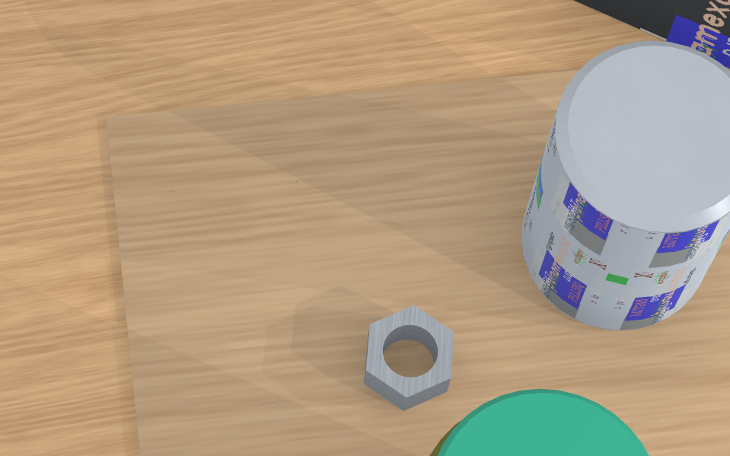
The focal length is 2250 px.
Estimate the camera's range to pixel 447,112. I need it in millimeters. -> 906 mm
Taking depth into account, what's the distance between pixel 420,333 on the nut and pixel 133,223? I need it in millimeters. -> 121 mm
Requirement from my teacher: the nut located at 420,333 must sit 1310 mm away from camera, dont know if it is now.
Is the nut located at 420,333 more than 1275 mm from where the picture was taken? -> No
